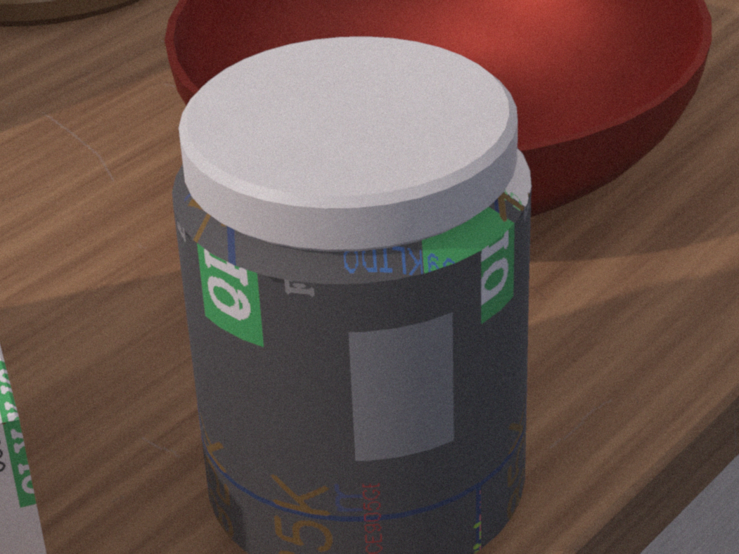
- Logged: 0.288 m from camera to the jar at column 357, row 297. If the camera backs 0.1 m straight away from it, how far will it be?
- 0.388 m
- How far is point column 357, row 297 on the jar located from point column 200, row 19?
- 0.197 m
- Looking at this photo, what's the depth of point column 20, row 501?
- 0.307 m
